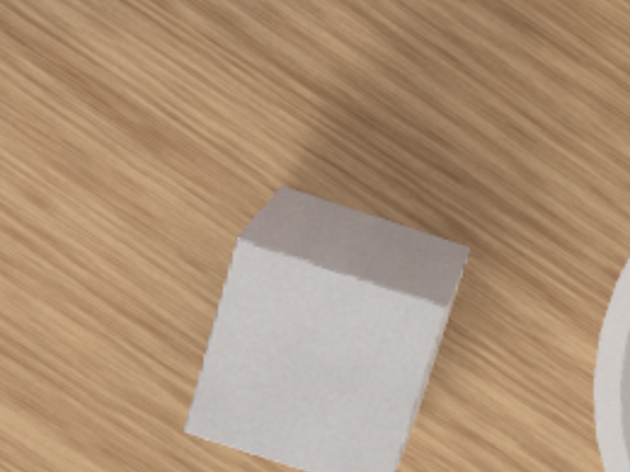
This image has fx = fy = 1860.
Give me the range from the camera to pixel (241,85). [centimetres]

32.2 cm

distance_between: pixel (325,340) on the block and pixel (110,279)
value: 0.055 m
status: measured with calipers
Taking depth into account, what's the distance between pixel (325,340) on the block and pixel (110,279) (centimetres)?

5.5 cm

